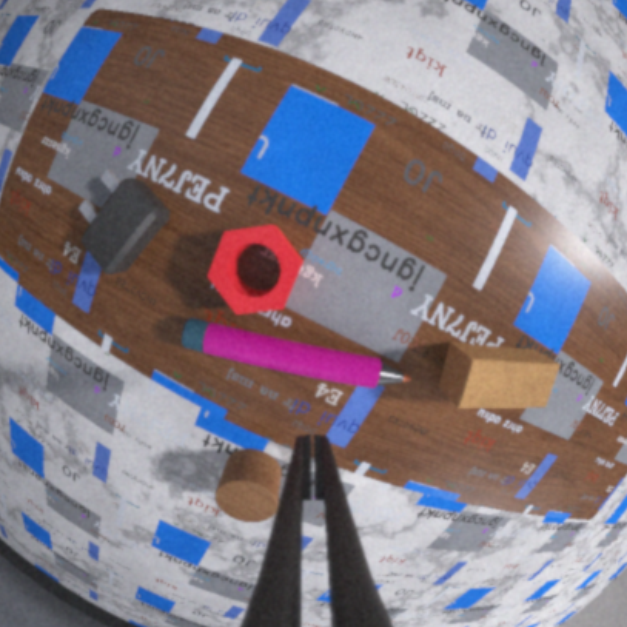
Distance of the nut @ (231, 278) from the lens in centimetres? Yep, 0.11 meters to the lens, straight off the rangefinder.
11 cm
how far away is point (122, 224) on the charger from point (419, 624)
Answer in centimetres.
36.8 cm
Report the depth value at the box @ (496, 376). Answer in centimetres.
10.8 cm
